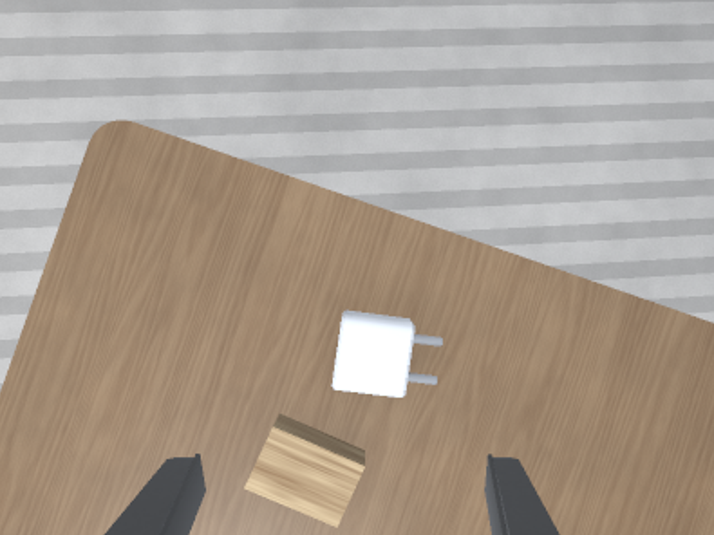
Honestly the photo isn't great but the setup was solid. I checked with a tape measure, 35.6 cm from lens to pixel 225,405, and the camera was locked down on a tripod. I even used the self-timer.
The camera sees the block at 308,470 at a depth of 33 cm.
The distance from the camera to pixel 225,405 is 35.6 cm.
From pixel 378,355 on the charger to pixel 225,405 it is 9.9 cm.
